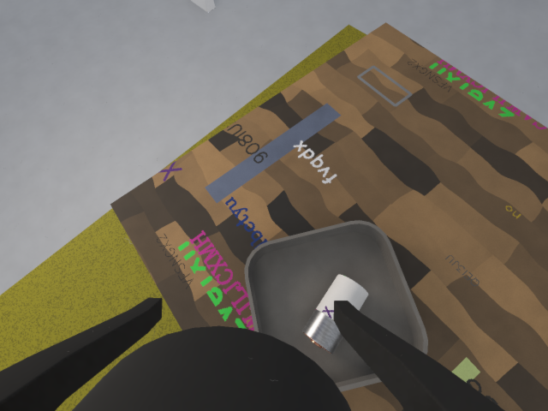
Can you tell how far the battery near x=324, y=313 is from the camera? 21 cm
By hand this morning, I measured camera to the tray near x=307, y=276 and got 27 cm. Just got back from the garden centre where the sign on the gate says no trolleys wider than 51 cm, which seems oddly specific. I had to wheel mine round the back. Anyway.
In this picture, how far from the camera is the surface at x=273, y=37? 147 cm
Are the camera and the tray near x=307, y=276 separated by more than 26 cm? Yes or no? yes
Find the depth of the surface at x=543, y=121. 115 cm
